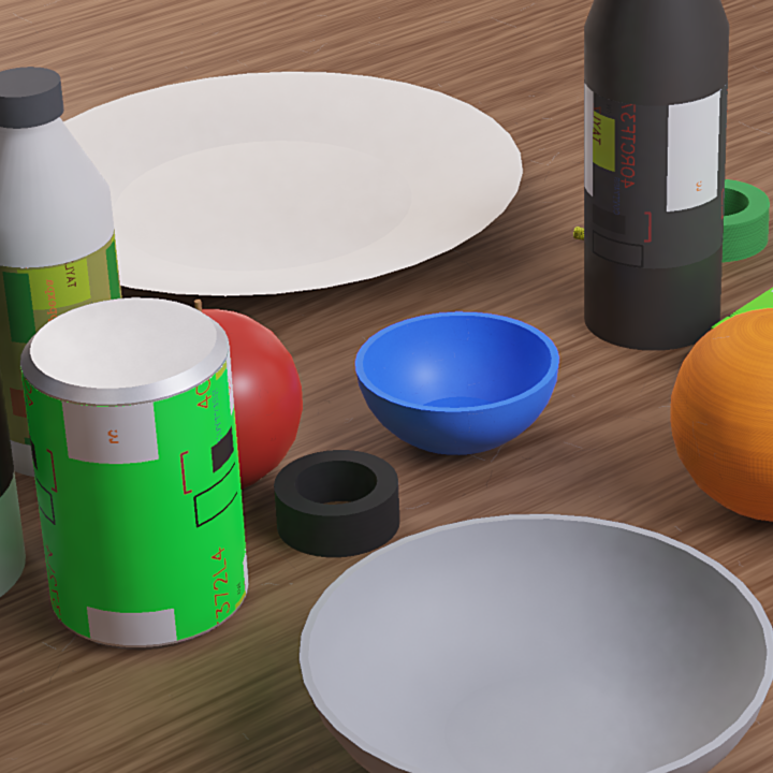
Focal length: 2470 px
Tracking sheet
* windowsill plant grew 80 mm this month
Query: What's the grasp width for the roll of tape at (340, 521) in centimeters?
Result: 4.7
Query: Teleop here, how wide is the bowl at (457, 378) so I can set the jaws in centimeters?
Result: 7.8
